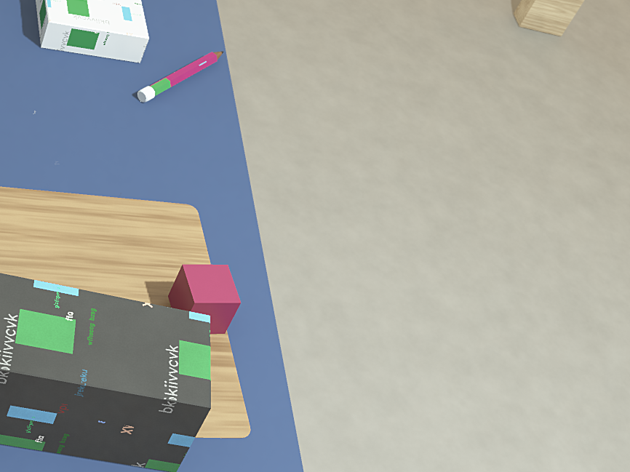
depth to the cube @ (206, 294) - 792 mm.
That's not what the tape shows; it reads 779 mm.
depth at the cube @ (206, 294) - 779 mm.
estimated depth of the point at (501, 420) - 1856 mm.
